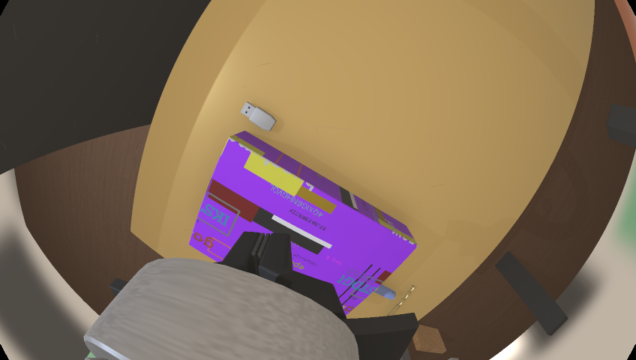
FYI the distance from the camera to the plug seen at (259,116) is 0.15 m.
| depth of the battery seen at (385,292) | 0.199 m |
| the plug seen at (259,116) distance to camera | 0.15 m |
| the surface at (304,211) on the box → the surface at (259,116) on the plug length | 0.073 m |
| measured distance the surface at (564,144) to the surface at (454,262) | 1.426 m |
